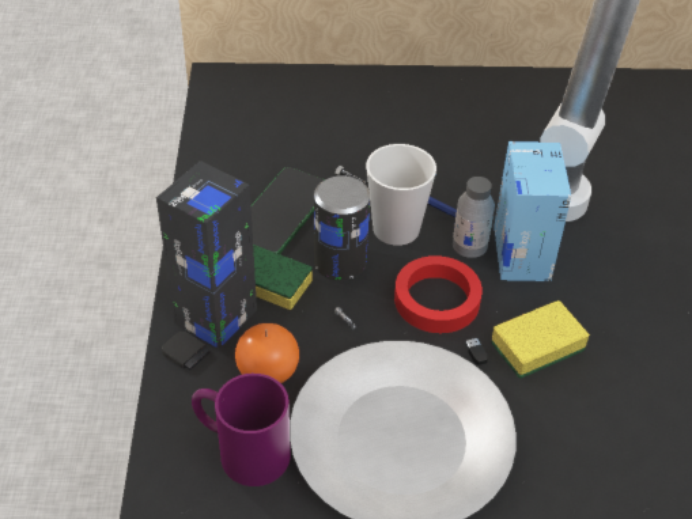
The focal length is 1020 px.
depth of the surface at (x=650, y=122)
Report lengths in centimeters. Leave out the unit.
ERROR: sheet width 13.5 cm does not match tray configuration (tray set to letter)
150.4
